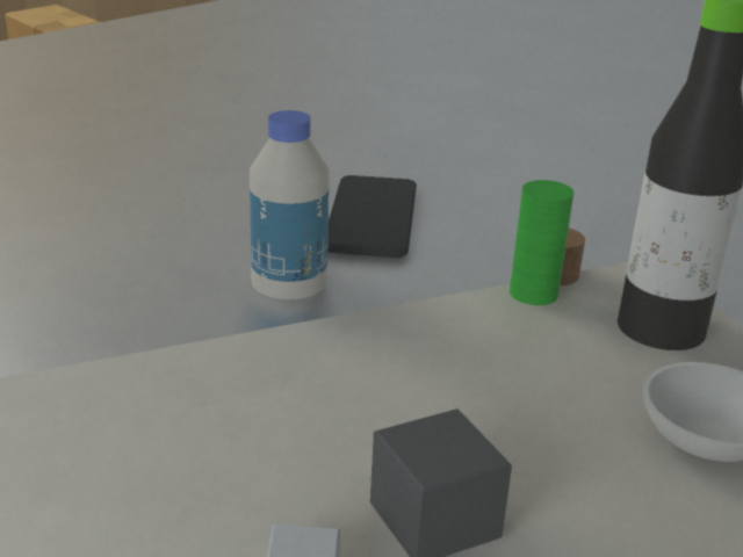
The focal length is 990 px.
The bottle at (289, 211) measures 6 cm across.
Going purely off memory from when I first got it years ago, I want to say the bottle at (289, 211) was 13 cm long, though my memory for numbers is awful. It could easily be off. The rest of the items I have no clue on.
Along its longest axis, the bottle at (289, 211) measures 14 cm.
